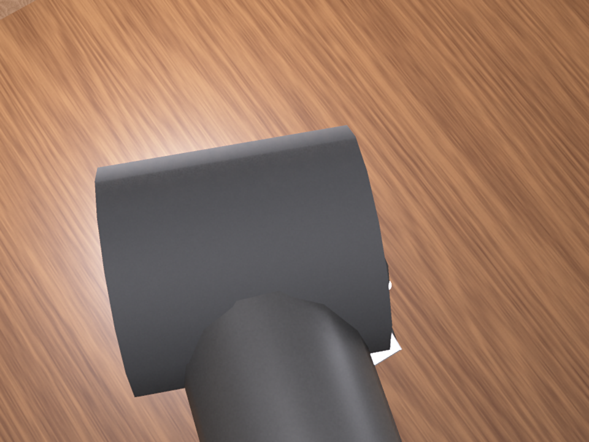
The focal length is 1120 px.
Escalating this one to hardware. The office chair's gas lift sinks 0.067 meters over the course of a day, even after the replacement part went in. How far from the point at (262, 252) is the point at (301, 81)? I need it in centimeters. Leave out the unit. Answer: 66.5
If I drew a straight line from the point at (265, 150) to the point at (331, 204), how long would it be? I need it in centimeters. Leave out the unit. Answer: 2.5
